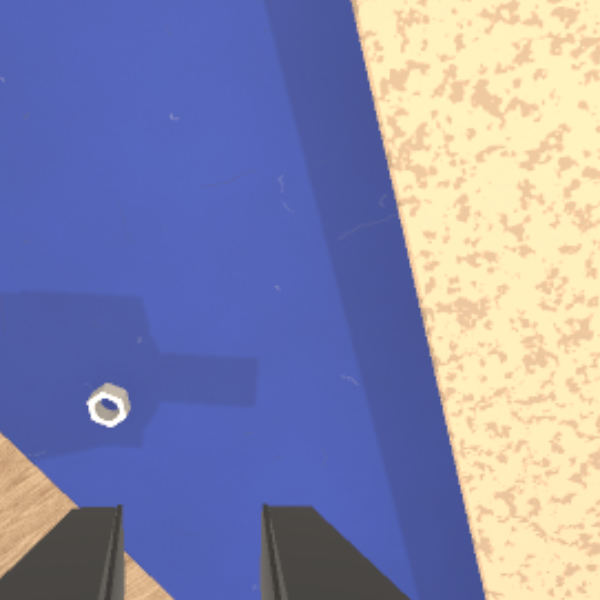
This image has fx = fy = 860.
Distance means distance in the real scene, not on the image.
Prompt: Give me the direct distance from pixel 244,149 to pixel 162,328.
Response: Somewhere around 52 mm.

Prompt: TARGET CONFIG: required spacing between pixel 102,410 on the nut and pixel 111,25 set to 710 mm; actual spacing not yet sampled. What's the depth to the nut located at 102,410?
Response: Approximately 229 mm.

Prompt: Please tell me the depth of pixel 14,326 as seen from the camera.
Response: It's roughly 221 mm from the lens.

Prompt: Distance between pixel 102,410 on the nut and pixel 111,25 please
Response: 101 mm or so.

